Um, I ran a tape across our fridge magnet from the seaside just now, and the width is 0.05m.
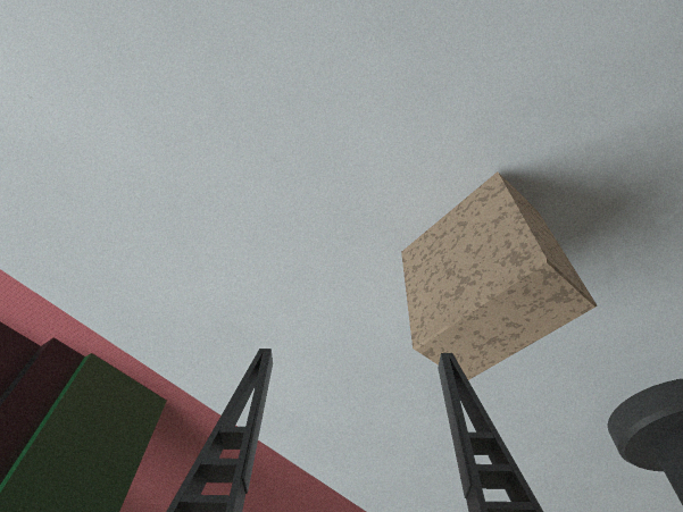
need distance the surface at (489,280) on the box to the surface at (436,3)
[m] Looks like 0.106m.
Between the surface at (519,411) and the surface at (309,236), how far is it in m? Approximately 0.211m.
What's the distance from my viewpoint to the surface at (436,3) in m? About 0.16m from the camera.
